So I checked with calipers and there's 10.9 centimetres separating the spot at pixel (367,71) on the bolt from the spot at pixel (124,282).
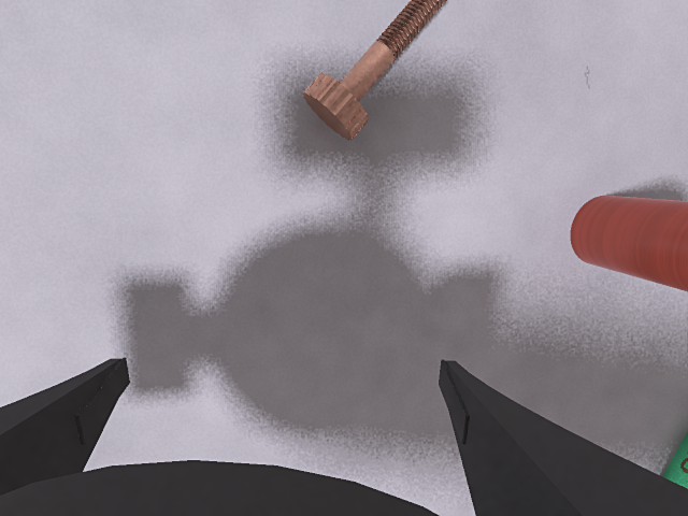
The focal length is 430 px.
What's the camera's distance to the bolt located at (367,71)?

That's 13.8 centimetres.

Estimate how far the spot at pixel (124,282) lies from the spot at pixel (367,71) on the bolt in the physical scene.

The answer is 10.9 centimetres.

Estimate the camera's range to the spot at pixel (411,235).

The depth is 16.9 centimetres.

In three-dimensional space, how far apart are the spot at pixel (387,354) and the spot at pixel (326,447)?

Straight line: 4.7 centimetres.

